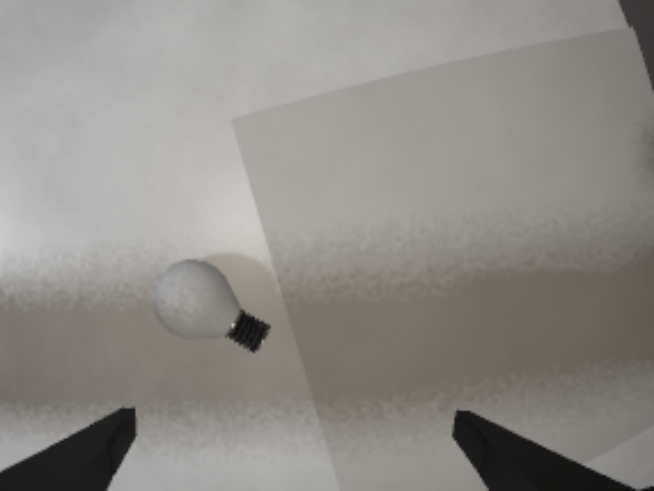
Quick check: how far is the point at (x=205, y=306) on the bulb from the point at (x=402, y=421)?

about 13.3 centimeters

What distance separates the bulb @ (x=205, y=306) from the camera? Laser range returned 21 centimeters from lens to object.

21 centimeters

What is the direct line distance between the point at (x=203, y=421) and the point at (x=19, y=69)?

about 20.4 centimeters

